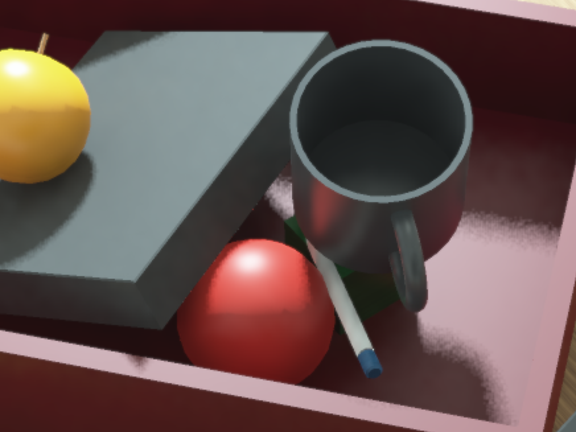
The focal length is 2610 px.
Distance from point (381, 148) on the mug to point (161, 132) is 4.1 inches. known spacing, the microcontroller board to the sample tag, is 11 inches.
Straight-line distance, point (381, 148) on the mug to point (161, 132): 4.1 inches.
